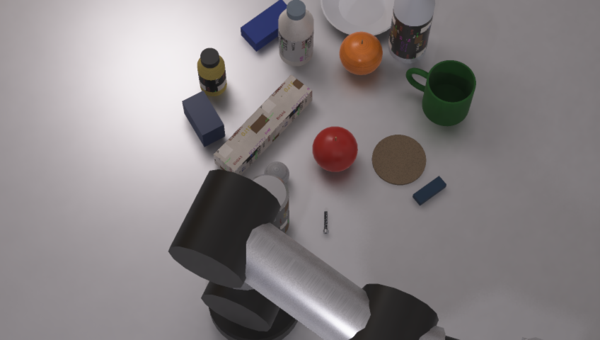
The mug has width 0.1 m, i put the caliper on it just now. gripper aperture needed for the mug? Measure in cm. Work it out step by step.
Actual size ≈ 10.0 cm (as stated)
So the width is 10.0 cm.
